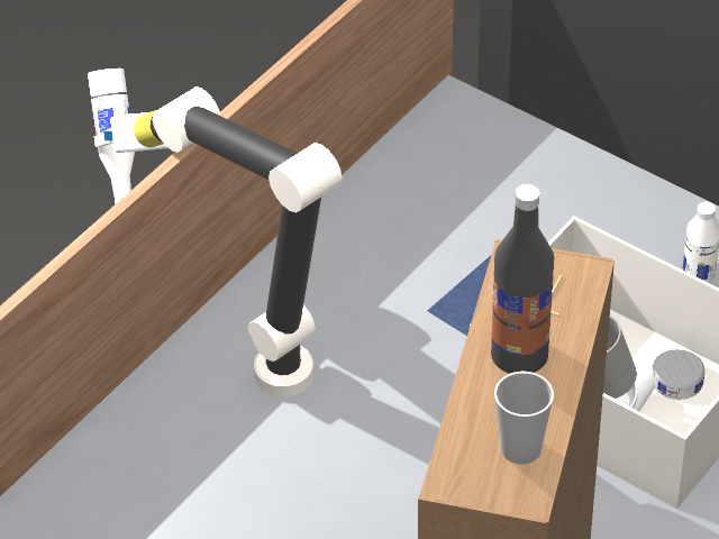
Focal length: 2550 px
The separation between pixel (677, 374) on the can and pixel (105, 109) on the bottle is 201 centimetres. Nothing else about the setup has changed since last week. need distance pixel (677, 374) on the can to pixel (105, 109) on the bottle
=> 201 centimetres
